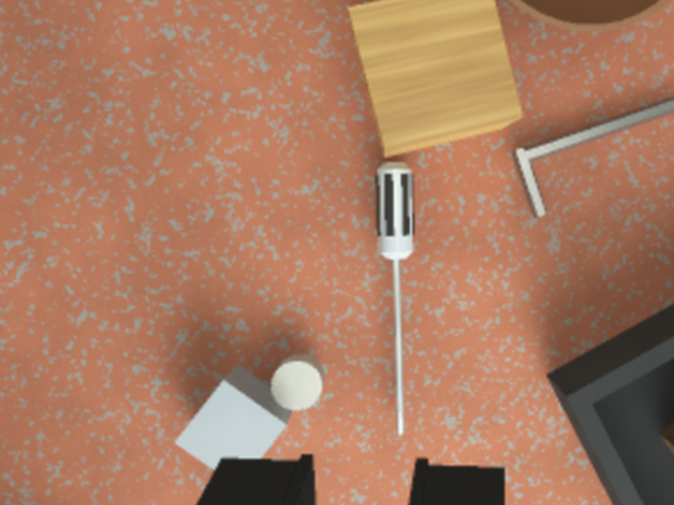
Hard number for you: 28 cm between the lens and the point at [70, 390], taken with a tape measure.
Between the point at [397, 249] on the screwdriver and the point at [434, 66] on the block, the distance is 6.5 cm.
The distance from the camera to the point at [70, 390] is 28 cm.
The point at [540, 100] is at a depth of 26.5 cm.
